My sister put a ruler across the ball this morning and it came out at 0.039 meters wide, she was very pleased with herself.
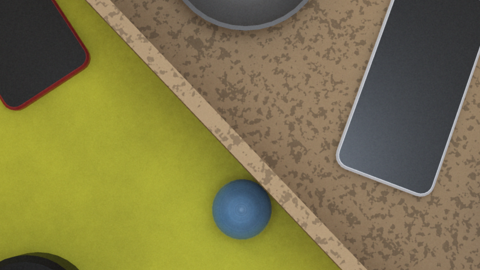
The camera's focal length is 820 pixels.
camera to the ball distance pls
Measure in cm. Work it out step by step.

Real size ~ 3.9 cm (as stated)
Edge pixels: (212, 209), (271, 209)
Apparent size = 271 - 212 = 59 px
Distance = focal length * real size / apparent size = 820 * 3.9 / 59 = 54.2 cm
